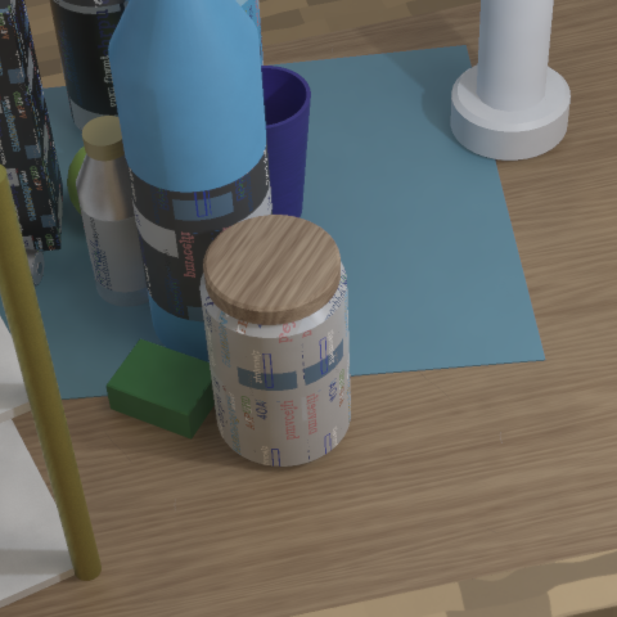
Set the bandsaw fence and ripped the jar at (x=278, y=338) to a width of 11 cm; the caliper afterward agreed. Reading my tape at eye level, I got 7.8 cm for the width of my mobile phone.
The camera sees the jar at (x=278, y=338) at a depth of 117 cm.
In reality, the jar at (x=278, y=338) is 11 cm wide.
